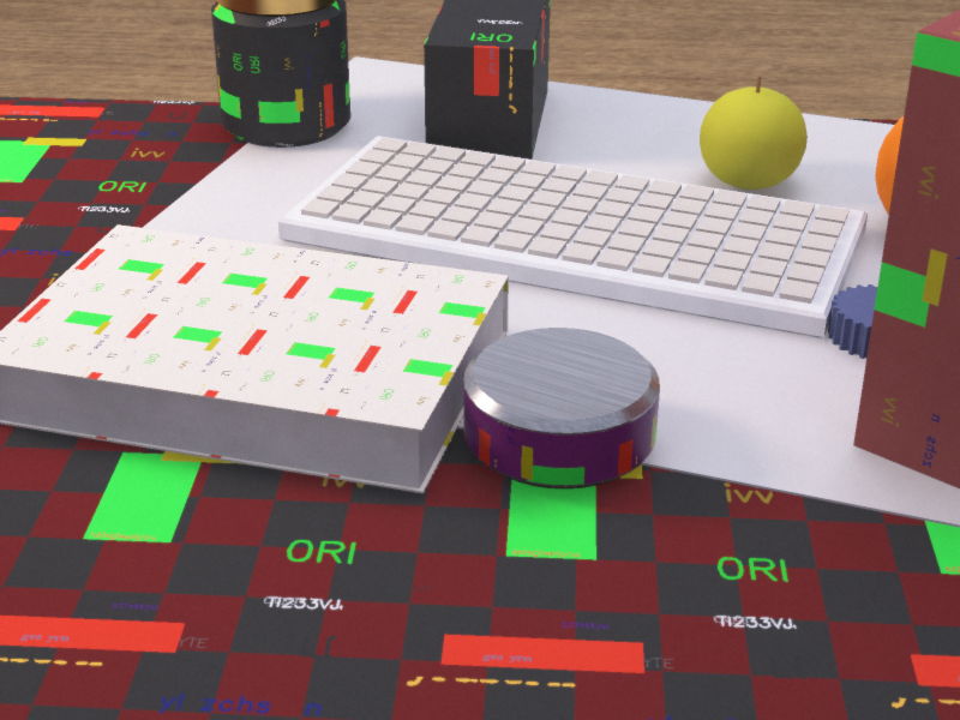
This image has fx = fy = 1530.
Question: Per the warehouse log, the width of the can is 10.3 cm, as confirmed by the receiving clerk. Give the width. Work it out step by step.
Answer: Real size ~ 10.3 cm (your figure)
There's nothing to calculate: the width is 10.3 cm.
